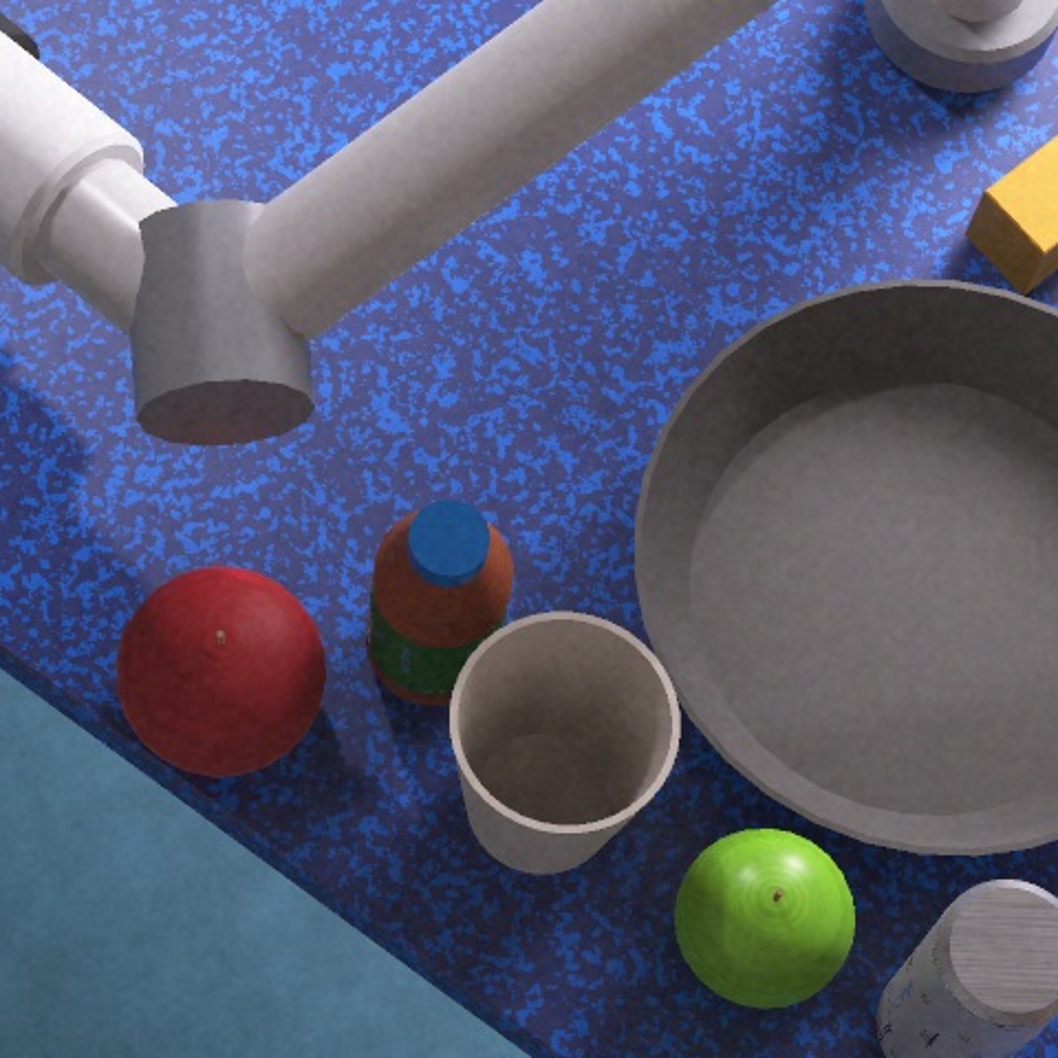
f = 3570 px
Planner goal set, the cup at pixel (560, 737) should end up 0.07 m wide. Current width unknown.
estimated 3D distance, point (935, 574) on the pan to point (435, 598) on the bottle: 0.24 m
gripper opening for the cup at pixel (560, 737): 0.09 m
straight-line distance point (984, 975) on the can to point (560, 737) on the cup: 0.22 m
